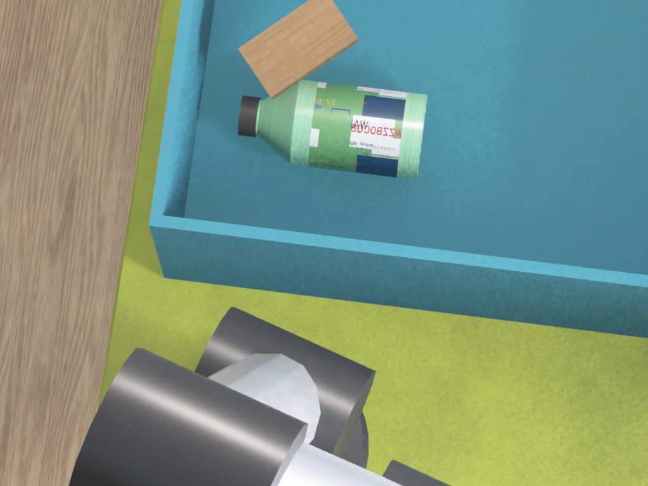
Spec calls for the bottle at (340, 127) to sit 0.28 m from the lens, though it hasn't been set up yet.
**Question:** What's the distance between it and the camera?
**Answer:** Around 2.22 m.

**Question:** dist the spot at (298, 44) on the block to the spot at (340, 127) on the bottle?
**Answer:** Around 0.08 m.

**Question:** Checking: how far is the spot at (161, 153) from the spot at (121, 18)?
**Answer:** Around 0.91 m.

